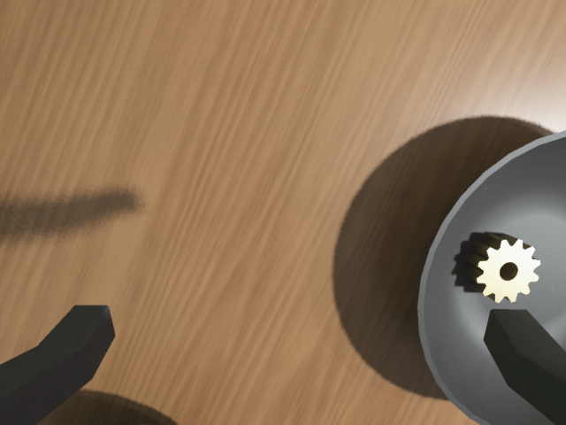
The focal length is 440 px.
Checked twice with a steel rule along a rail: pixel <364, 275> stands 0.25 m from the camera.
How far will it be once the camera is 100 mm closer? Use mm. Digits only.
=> 150
